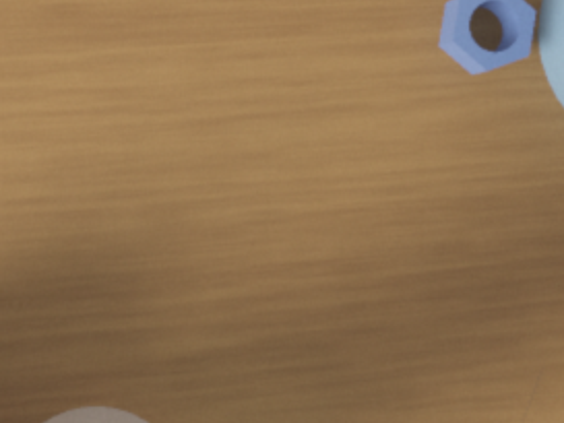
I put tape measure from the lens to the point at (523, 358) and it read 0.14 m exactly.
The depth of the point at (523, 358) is 0.14 m.
